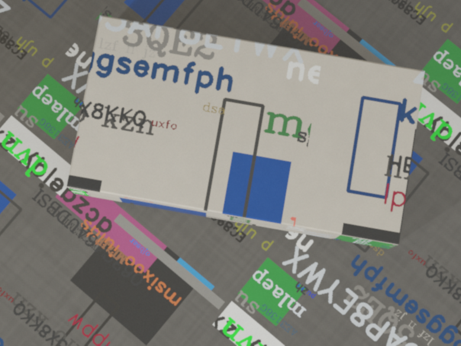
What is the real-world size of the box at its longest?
0.172 m
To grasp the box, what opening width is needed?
0.094 m
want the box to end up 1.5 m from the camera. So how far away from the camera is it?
0.621 m
